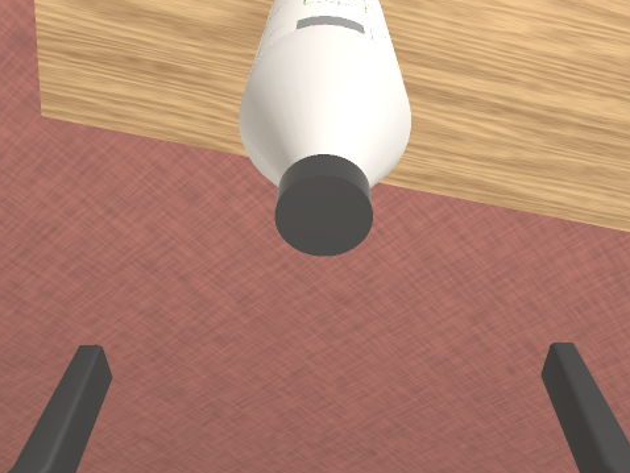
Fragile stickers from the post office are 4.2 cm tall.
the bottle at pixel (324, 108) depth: 18.7 cm.
